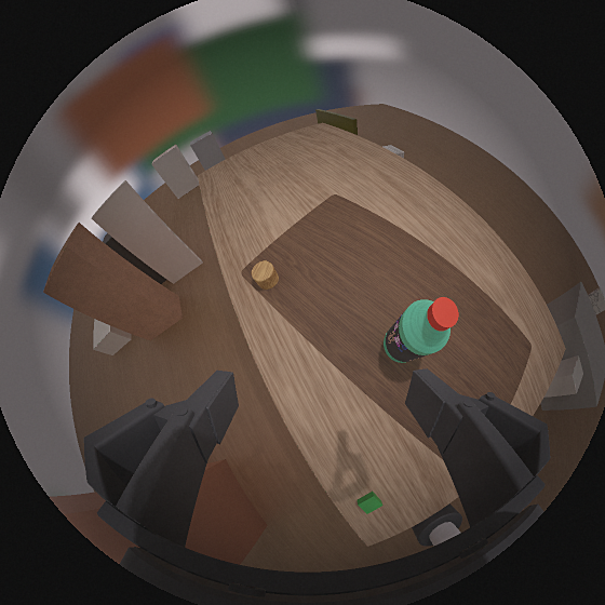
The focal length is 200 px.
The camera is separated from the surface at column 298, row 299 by 34.9 centimeters.
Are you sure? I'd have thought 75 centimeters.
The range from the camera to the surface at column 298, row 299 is 34.9 centimeters.
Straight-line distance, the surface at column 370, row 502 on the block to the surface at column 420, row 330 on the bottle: 27.8 centimeters.
